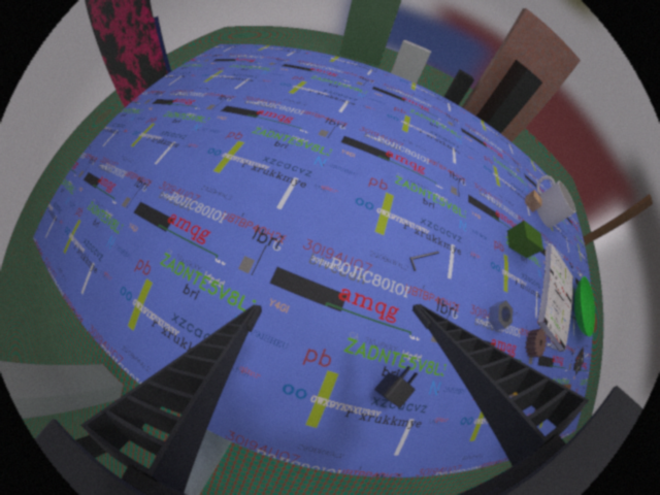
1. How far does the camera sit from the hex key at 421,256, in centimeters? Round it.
27
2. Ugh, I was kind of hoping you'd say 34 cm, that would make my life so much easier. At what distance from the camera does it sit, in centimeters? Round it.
27
